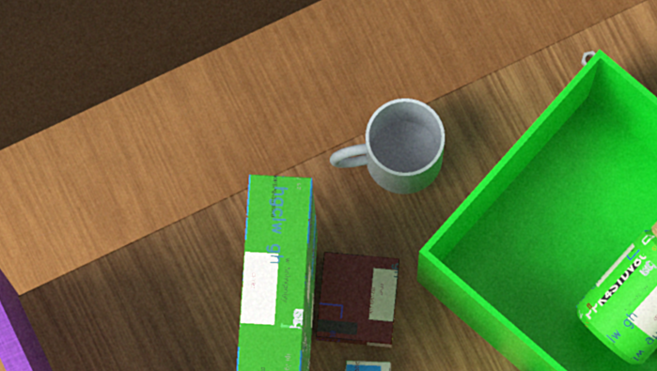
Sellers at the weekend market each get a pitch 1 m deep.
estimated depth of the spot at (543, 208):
3.07 m
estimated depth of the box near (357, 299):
3.03 m
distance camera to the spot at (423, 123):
3.07 m
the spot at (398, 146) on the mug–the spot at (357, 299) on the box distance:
0.16 m
